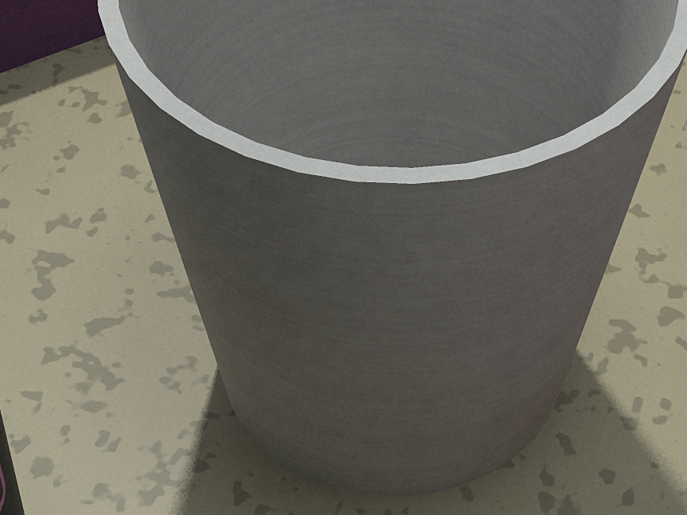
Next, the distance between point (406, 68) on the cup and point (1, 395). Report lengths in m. 0.093
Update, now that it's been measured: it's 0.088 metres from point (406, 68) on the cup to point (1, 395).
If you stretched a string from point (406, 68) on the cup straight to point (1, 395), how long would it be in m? 0.088
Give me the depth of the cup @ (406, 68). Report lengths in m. 0.315
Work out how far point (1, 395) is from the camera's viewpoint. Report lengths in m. 0.317
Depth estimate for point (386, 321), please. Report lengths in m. 0.258
